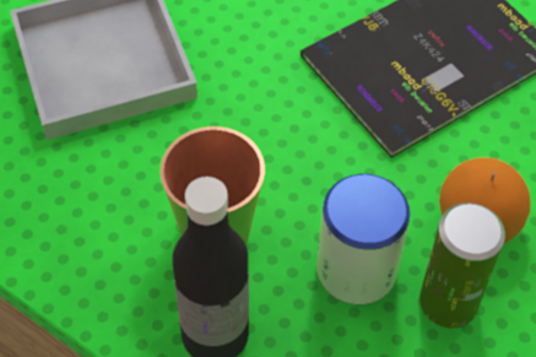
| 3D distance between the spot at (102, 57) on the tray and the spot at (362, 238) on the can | 0.392 metres. |
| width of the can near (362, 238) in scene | 0.07 metres. |
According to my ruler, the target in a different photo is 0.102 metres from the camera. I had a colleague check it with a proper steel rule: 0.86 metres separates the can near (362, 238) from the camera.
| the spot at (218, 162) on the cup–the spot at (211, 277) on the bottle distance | 0.183 metres. |
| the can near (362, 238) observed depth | 0.86 metres. |
